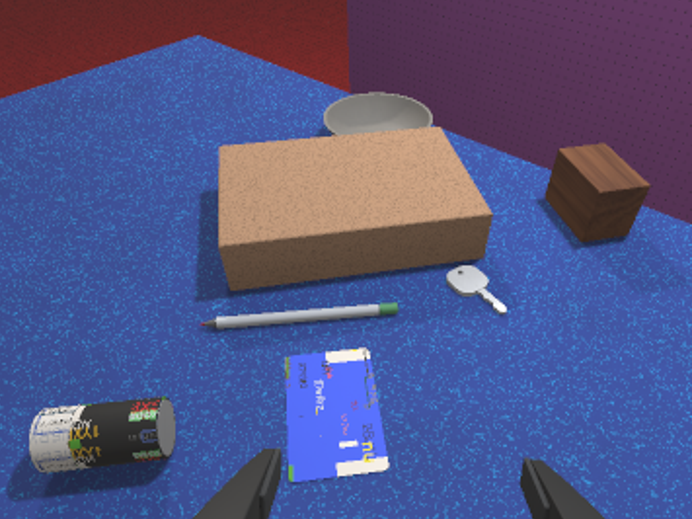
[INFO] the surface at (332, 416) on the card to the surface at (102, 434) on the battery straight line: 12 centimetres
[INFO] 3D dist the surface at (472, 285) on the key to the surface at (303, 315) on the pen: 12 centimetres
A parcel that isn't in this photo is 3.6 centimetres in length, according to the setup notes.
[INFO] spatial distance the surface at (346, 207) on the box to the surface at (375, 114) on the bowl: 22 centimetres
